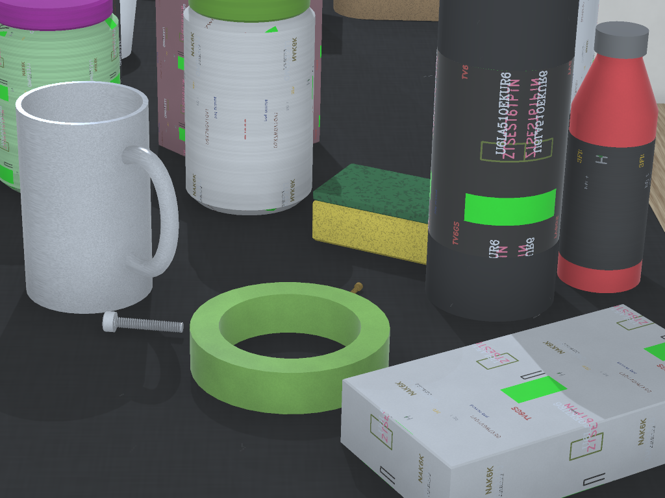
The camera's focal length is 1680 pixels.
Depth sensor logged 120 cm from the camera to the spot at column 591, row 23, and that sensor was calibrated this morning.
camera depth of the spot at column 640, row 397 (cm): 77
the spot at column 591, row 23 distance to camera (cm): 120
